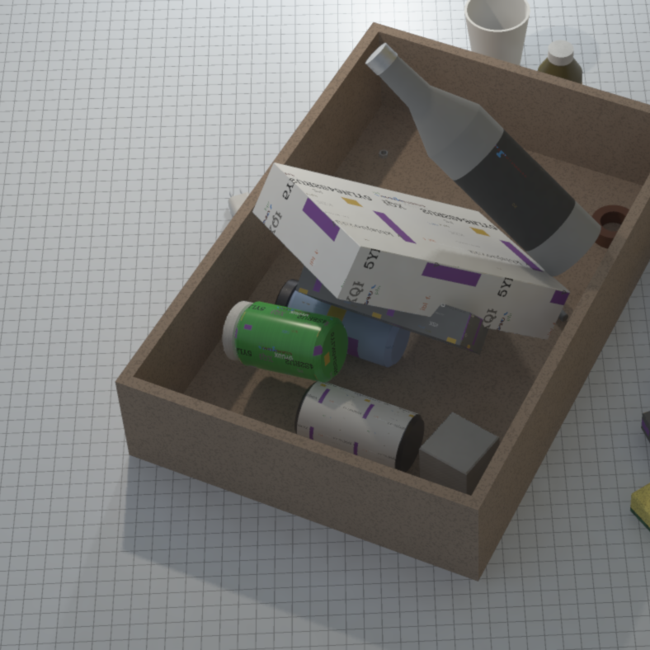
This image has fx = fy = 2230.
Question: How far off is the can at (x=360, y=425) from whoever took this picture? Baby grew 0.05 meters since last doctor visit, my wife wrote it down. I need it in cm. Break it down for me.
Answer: Physical size: about 13.1 cm
Endpoints: (300, 403), (419, 446)
Apparent size = sqrt((419 - 300)^2 + (446 - 403)^2) = 127 px
Depth = focal length * physical size / apparent size = 2230 * 13.1 / 127 = 230.0 cm
